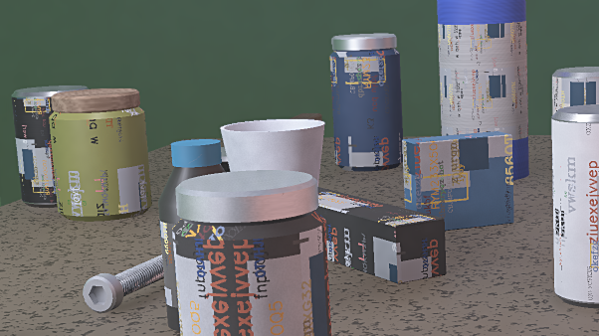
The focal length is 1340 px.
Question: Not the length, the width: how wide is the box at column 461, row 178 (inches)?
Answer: About 3.6in.

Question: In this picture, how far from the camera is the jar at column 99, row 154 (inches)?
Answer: About 46.4in from the camera.

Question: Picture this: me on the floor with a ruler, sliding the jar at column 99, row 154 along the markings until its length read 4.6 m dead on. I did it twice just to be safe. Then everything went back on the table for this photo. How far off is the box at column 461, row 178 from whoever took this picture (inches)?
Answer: It's roughly 43in from the lens.

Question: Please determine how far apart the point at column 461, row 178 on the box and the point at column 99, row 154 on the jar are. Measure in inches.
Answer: Around 12.9in.

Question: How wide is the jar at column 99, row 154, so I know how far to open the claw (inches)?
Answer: My estimate is 3.2in.

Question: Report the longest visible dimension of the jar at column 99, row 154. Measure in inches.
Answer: I think there's been a mix-up: it looks like 4.6in, not 4.6 m.

